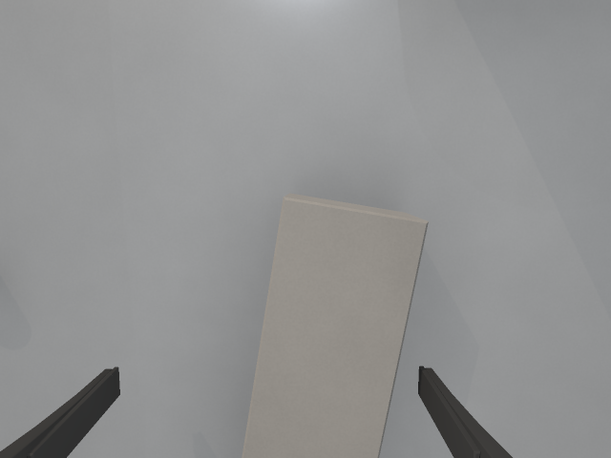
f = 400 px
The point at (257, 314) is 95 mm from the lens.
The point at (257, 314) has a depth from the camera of 95 mm.
